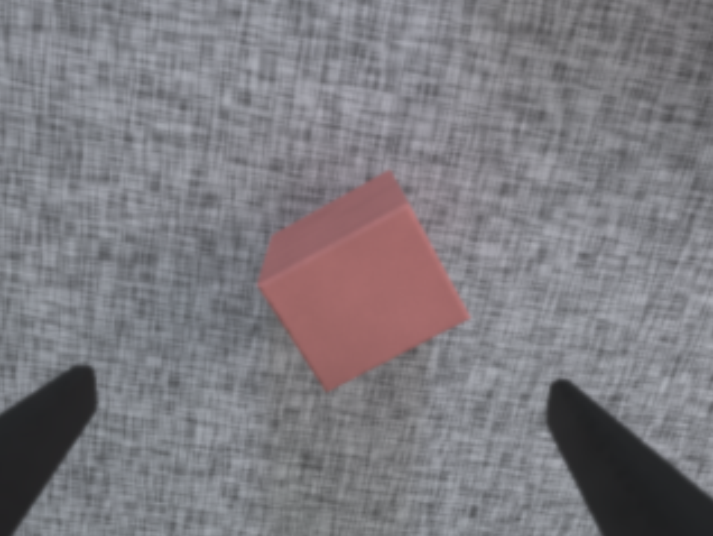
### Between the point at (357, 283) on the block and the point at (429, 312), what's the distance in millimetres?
23

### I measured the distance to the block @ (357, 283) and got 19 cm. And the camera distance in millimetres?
190

